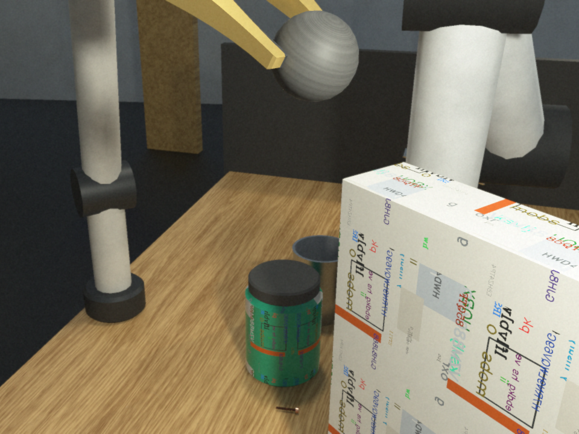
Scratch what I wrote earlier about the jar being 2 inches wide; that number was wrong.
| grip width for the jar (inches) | 3 |
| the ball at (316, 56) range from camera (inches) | 11 |
